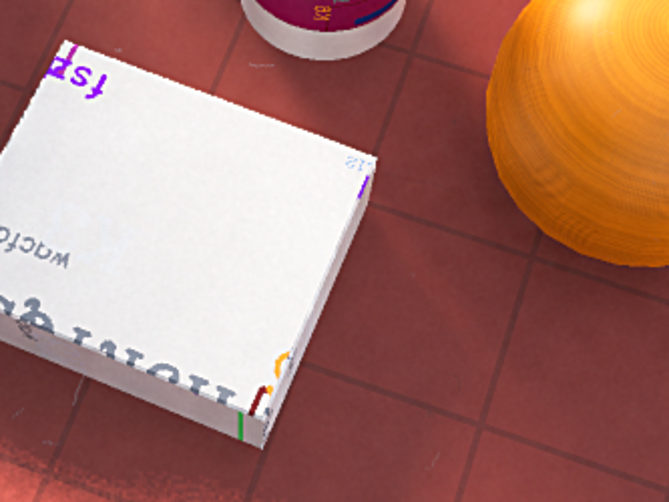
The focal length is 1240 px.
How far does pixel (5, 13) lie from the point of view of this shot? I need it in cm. 35.7
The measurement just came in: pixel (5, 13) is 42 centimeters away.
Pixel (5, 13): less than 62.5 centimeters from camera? Yes.
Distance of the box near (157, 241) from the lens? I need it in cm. 35.4
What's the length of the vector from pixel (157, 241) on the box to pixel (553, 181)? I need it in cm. 11.3
